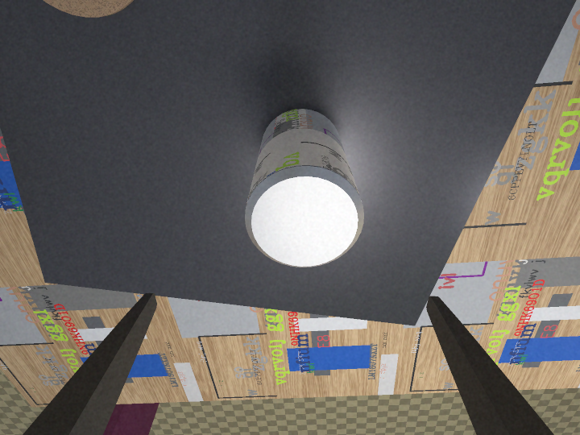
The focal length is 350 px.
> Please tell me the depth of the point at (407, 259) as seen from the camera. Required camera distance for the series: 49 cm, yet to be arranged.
approximately 35.4 cm
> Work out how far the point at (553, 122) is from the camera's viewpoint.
approximately 28 cm
